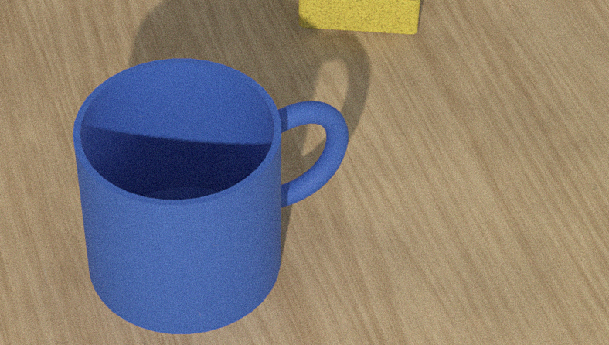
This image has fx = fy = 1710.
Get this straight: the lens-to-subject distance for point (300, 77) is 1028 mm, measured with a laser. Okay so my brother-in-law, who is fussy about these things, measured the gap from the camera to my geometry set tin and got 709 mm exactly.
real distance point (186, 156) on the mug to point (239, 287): 96 mm
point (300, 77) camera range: 1028 mm
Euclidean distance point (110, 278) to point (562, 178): 269 mm
